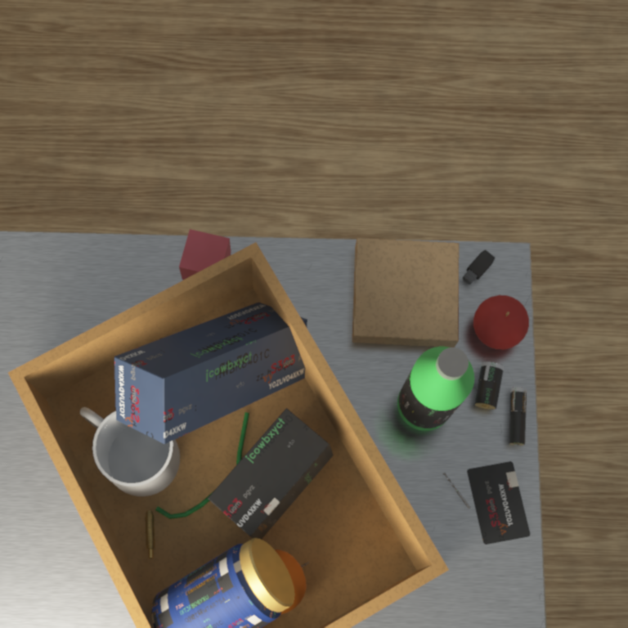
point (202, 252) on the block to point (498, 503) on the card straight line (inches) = 17.4
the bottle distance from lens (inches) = 43
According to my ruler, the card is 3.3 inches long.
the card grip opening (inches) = 2.1
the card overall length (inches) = 3.3
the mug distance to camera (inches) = 48.5
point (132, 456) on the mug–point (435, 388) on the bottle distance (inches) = 14.3
